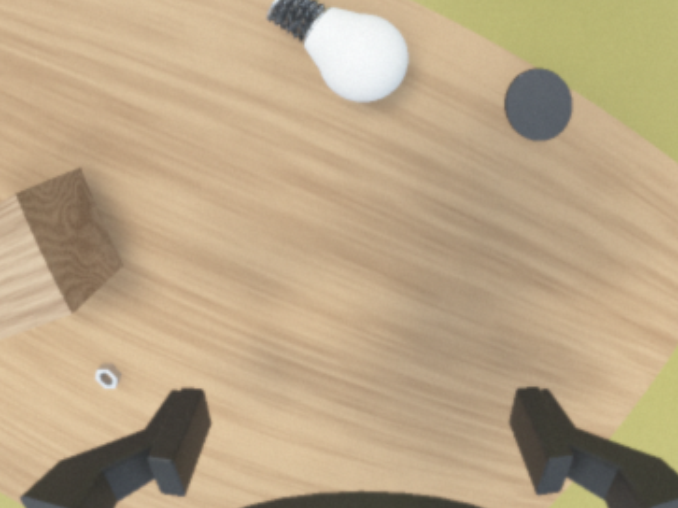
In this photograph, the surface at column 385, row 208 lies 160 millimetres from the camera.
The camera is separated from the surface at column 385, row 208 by 160 millimetres.
